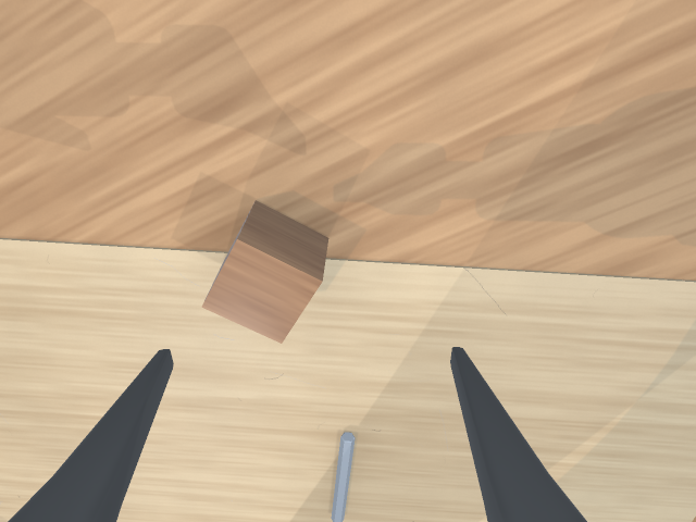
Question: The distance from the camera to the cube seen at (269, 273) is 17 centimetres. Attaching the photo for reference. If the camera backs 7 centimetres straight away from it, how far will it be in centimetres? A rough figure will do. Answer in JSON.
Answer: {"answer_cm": 24}

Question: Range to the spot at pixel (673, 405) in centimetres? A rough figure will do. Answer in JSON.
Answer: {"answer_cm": 23}

